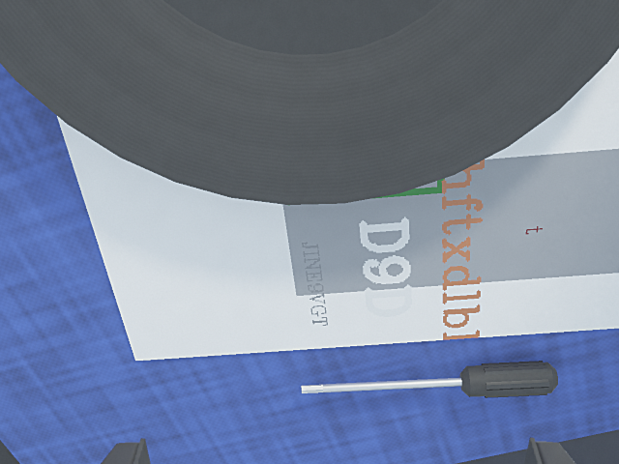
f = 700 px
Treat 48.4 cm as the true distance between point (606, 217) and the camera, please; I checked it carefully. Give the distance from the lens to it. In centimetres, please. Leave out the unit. 48.4
